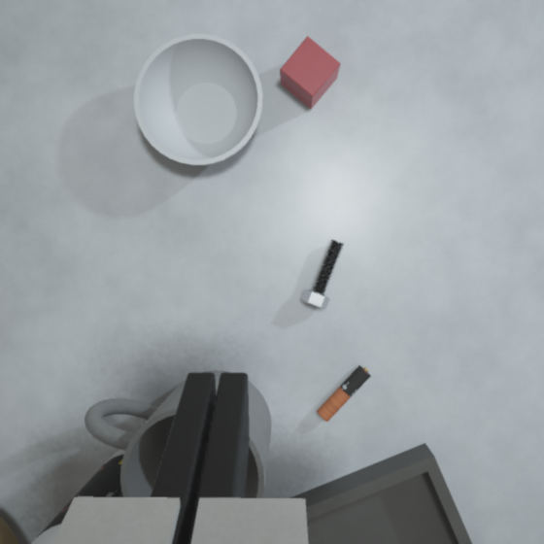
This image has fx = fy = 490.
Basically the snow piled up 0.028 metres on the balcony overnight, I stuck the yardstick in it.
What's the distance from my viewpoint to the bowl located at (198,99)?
0.339 metres.
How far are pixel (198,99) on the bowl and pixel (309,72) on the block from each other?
0.079 metres.
